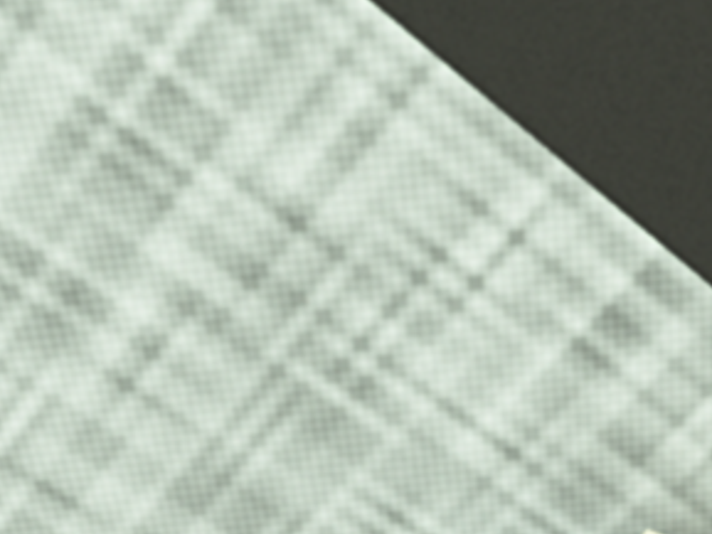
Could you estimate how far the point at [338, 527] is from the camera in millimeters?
191 millimetres
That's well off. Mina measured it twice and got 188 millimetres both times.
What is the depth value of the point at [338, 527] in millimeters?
188 millimetres
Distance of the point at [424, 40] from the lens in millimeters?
157 millimetres
